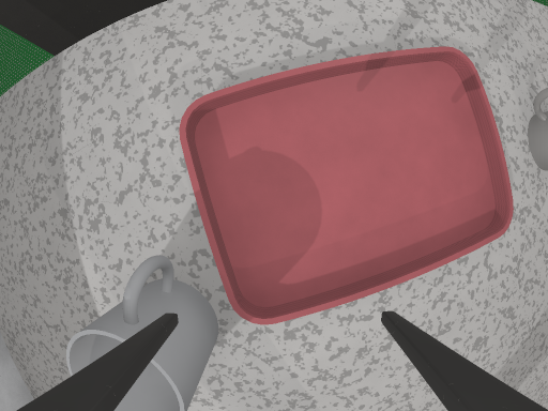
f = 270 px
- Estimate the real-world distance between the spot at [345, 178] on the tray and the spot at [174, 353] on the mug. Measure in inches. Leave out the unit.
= 7.3
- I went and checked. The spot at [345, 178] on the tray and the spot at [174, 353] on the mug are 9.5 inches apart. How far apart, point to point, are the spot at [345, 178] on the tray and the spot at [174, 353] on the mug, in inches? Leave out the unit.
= 9.5
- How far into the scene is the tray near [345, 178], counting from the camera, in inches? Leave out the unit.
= 11.4
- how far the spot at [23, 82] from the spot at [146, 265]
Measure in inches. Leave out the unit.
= 17.2
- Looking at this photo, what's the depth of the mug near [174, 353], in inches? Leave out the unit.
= 7.3
